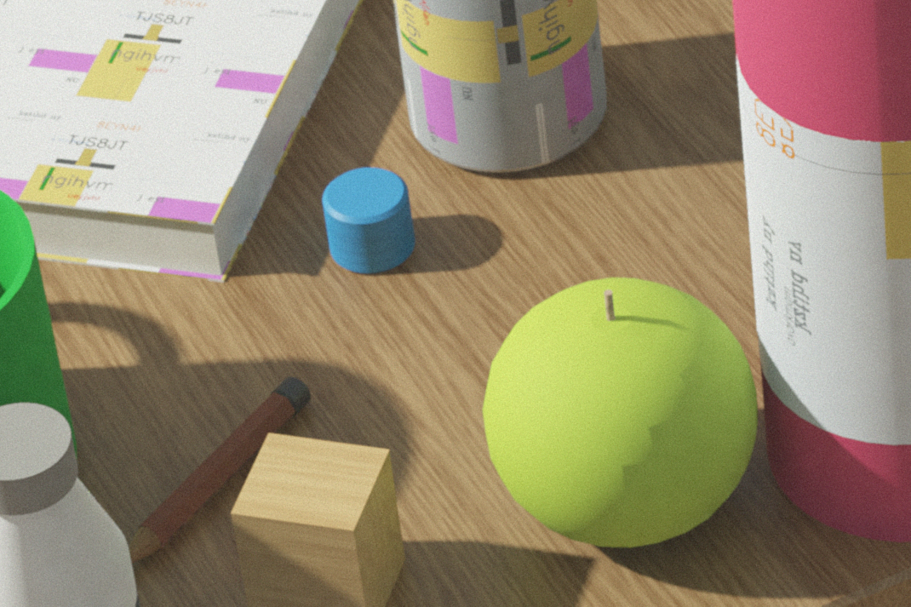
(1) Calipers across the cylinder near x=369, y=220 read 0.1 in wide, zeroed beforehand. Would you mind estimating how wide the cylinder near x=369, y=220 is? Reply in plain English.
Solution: Roughly 0.1 feet. The 0.1 in figure must have the wrong number or unit.
